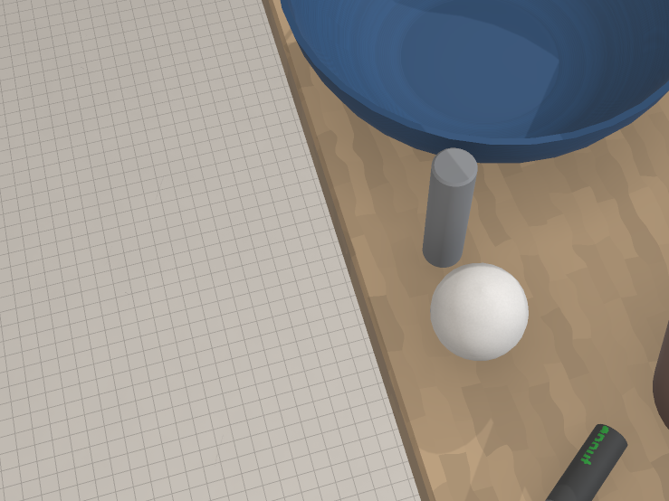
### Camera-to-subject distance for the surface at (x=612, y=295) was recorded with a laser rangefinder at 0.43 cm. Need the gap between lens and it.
I think there's been a mix-up: it looks like 0.434m, not 0.43 cm.

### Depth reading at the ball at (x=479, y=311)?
around 0.39m

